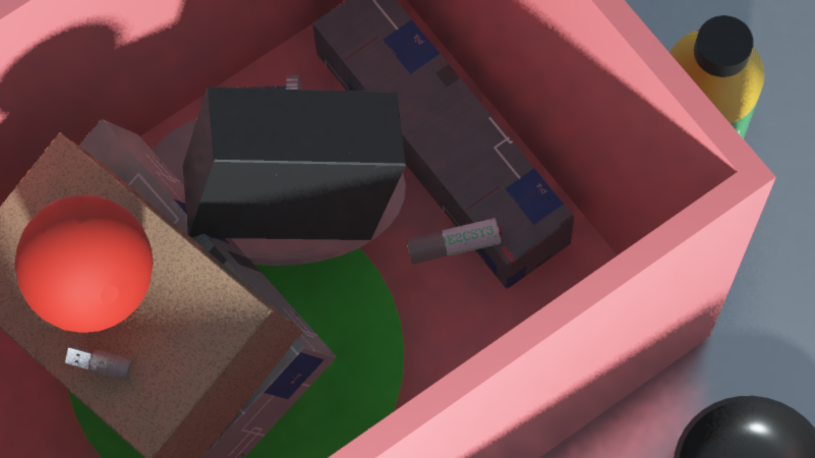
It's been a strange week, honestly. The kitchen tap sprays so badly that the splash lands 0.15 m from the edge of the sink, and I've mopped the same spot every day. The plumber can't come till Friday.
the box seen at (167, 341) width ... 0.1 m
